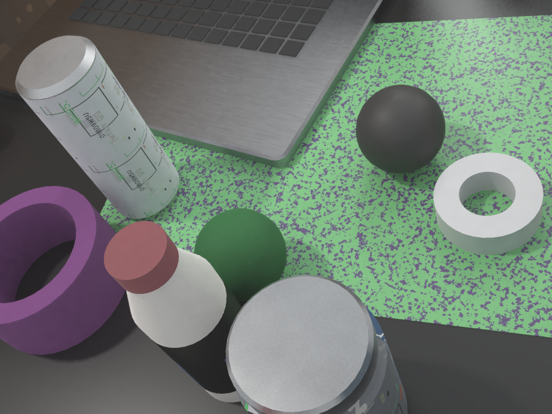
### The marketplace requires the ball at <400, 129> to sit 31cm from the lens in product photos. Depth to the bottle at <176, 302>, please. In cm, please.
about 29.3cm

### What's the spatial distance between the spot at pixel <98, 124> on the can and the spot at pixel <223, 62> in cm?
about 16.6cm

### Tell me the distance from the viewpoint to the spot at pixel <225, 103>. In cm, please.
about 50.4cm

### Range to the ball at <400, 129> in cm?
about 39cm

